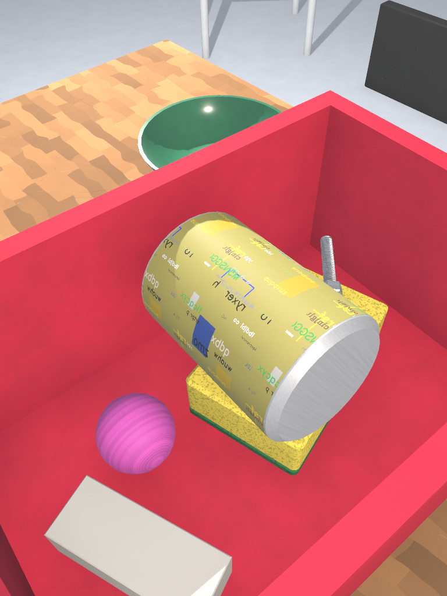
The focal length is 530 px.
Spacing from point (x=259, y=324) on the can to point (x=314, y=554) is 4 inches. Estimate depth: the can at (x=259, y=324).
9 inches

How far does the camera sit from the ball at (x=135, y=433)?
11 inches

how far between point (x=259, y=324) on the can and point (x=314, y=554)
4 inches

